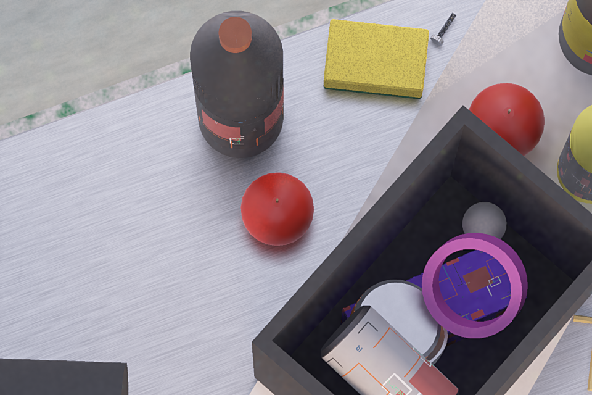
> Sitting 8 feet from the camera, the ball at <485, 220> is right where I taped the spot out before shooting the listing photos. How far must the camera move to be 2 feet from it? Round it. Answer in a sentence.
Going by the figure you gave, it's 6 feet.
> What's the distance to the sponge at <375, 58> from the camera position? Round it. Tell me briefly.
8 feet.
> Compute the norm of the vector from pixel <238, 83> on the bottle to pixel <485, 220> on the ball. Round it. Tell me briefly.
Straight line: 1 foot.
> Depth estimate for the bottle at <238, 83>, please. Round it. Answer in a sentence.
The depth is 8 feet.
